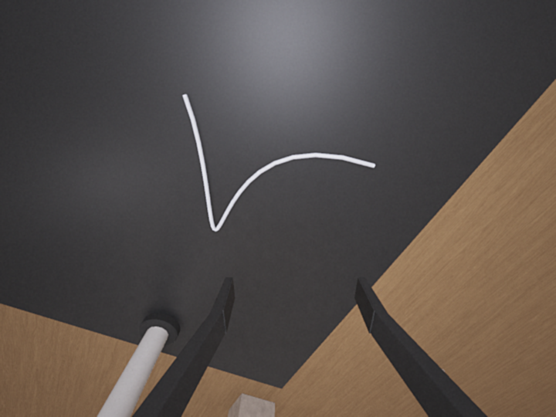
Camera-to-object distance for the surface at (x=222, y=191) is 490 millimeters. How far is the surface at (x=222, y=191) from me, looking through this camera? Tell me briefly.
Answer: Based on your figure, 490 millimeters.
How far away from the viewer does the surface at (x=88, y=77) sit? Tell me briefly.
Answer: Depth: 403 millimeters.
